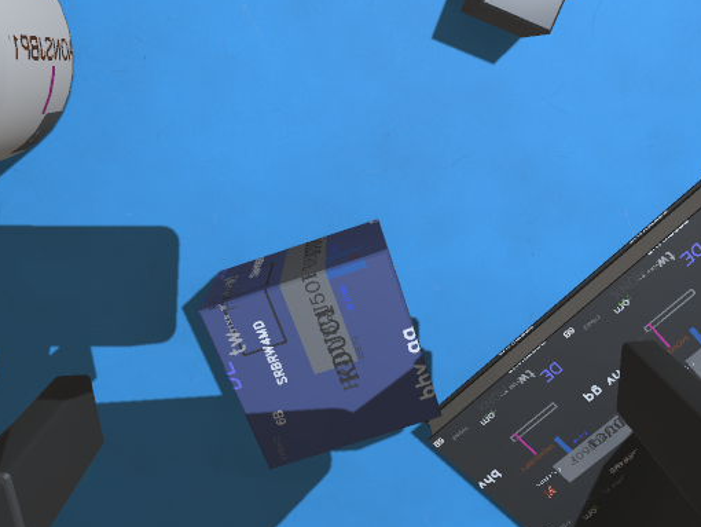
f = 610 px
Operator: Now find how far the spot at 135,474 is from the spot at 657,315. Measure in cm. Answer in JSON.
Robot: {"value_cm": 21.1}
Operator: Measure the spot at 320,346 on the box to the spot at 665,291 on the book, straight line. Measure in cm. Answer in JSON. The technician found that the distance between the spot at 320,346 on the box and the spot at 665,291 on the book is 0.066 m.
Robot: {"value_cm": 6.6}
